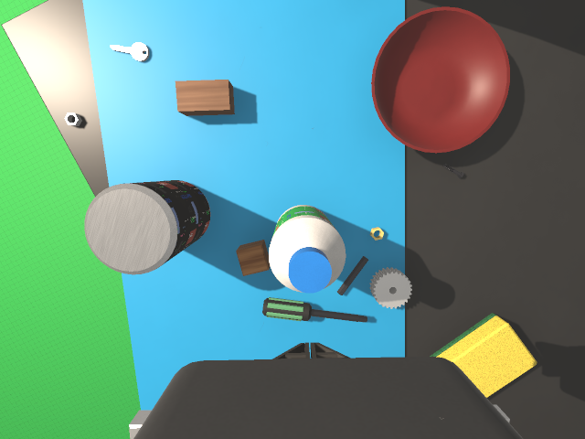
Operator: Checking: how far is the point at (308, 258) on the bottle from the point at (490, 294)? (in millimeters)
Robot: about 281 millimeters
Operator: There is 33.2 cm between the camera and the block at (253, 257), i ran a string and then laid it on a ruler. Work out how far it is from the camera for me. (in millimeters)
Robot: 332 millimeters
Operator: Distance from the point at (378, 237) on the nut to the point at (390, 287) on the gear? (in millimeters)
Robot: about 57 millimeters
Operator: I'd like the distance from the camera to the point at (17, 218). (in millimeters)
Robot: about 1025 millimeters
